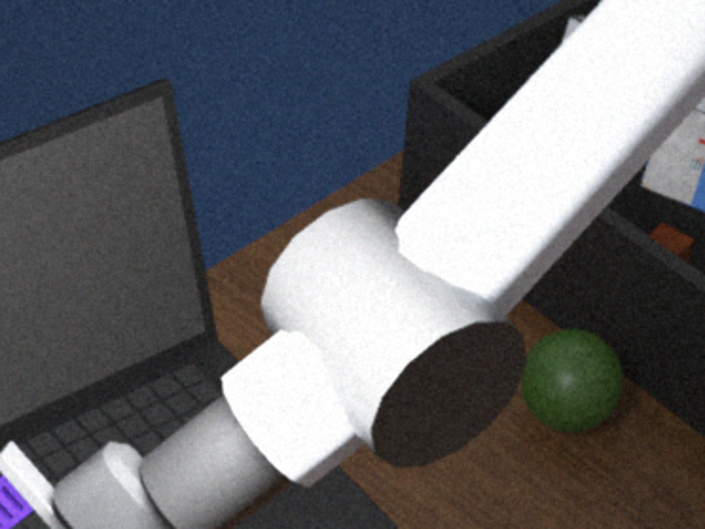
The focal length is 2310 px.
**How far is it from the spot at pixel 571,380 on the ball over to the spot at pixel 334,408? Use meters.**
0.586 m.

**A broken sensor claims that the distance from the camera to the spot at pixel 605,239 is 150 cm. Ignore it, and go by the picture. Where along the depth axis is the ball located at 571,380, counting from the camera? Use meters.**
1.539 m.

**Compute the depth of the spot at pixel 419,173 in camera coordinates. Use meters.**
1.709 m.

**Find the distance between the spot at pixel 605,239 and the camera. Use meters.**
1.578 m.

